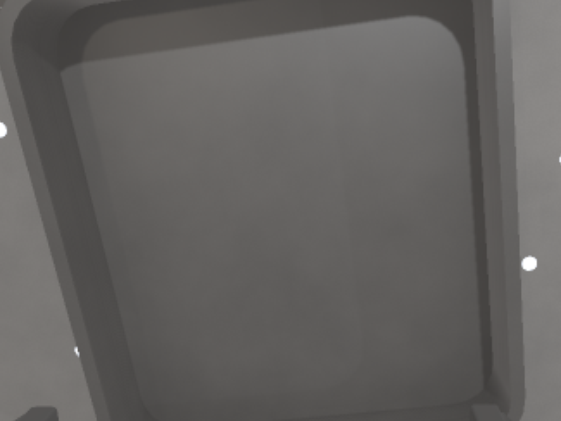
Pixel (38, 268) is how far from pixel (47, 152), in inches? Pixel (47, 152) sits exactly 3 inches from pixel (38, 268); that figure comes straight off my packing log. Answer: 3 inches
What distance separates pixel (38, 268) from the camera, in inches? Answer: 12 inches
